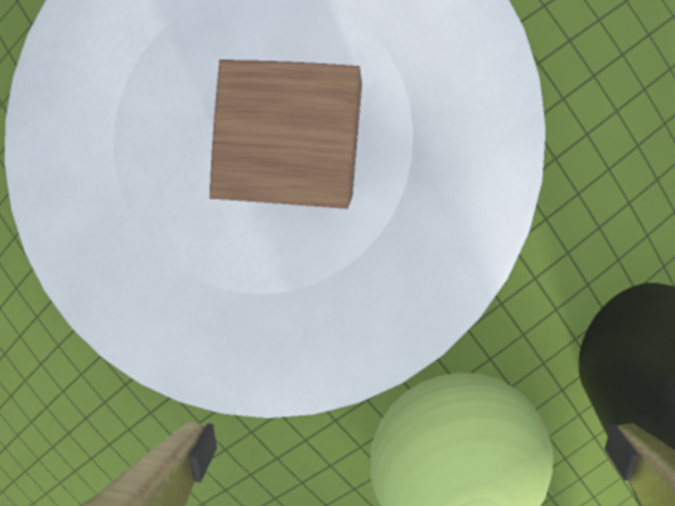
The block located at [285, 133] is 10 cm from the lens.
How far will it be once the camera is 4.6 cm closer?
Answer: 5.4 cm.
